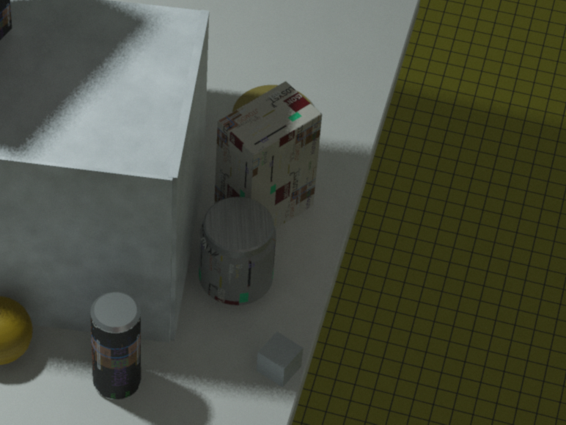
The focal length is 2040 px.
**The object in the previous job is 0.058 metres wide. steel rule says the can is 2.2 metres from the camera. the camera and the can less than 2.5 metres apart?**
yes

